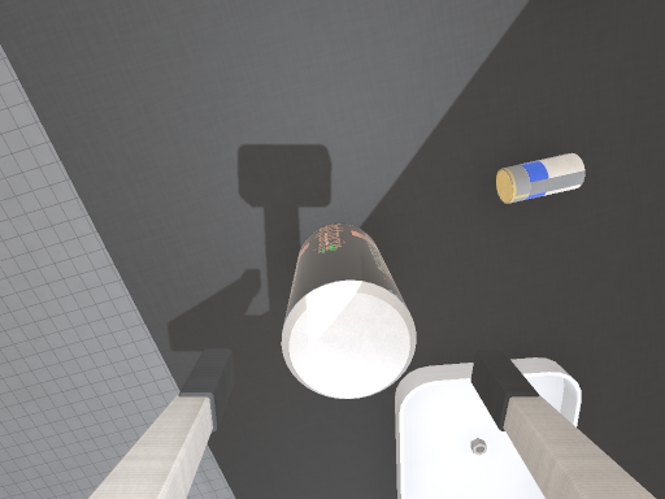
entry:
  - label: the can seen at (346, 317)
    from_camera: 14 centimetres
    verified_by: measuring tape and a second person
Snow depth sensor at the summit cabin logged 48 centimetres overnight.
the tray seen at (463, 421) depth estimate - 28.8 centimetres.
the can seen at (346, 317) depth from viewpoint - 14 centimetres.
